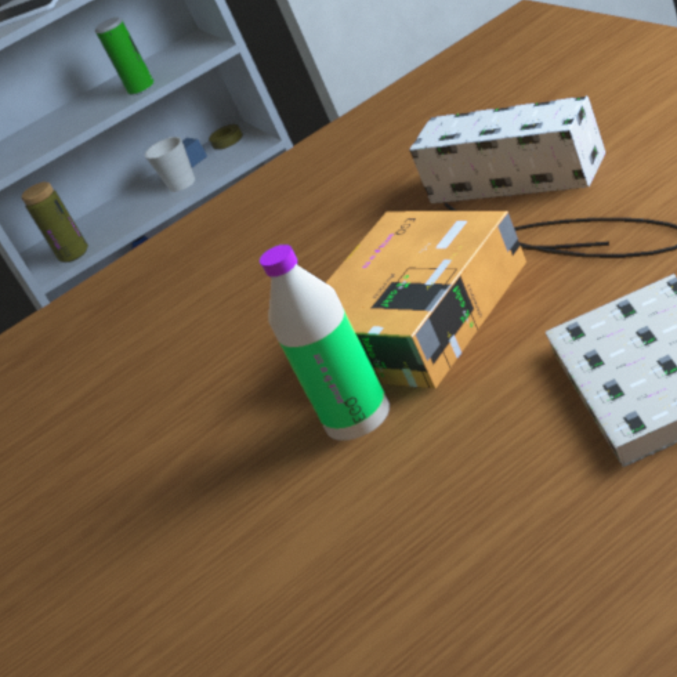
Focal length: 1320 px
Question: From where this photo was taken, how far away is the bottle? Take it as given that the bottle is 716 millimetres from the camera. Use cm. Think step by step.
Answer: Distance from the camera ≈ 71.6 cm (from the question)
So the depth is 71.6 cm.
